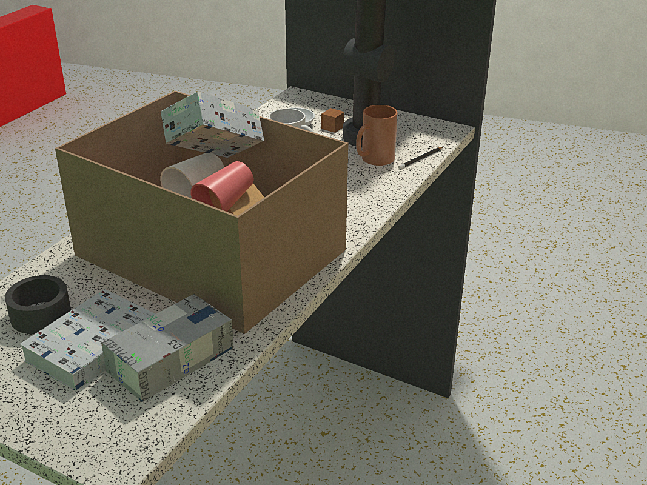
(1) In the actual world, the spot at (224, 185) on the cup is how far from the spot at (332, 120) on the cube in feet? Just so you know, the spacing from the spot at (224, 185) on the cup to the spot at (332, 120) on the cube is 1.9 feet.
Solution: 1.9 feet
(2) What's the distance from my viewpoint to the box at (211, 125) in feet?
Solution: 4.1 feet
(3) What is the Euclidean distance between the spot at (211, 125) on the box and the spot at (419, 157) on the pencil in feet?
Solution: 1.8 feet
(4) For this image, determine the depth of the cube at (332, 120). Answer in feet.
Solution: 5.7 feet
